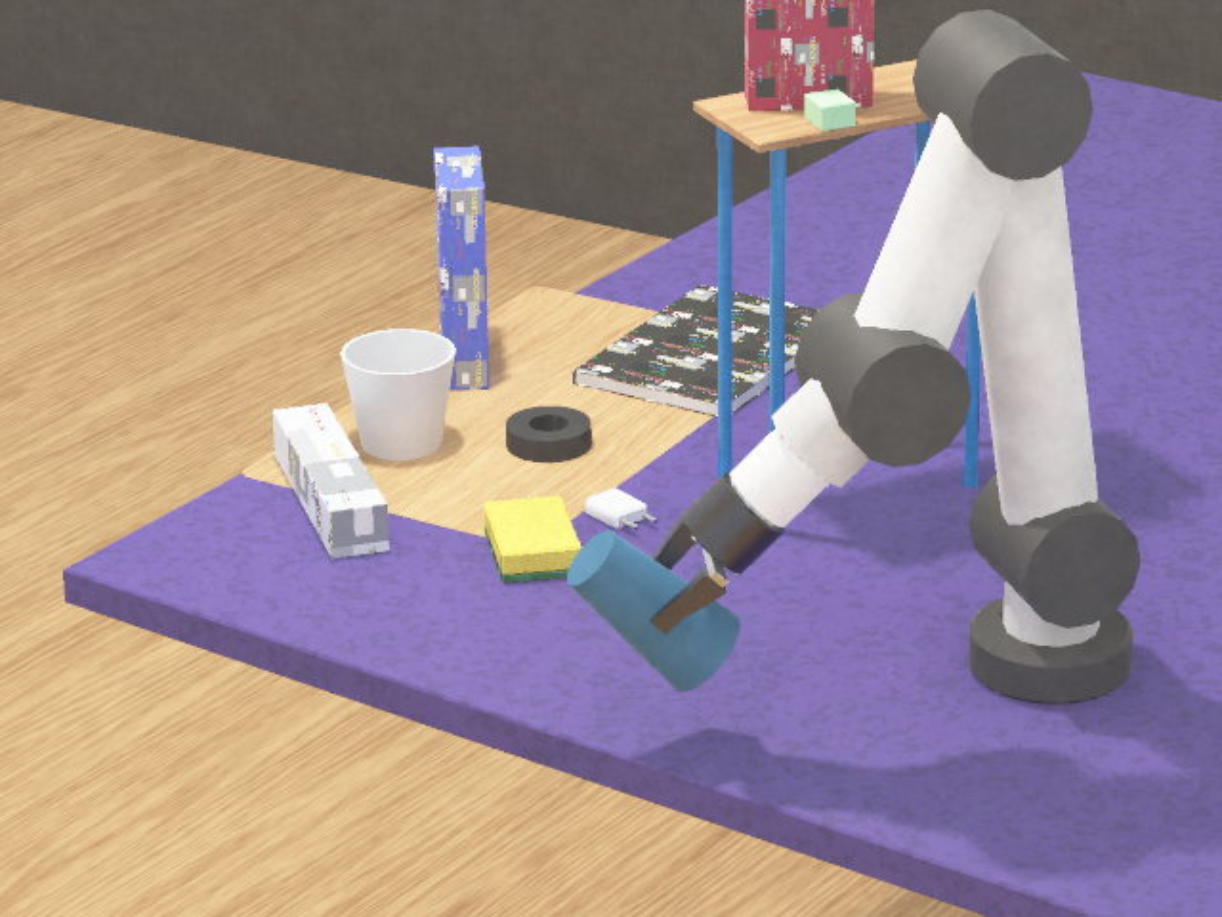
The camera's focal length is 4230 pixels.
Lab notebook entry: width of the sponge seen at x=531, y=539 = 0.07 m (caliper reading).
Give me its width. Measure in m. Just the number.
0.07

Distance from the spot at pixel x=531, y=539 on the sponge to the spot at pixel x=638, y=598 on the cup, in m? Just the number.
0.35

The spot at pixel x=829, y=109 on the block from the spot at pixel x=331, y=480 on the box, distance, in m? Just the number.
0.52

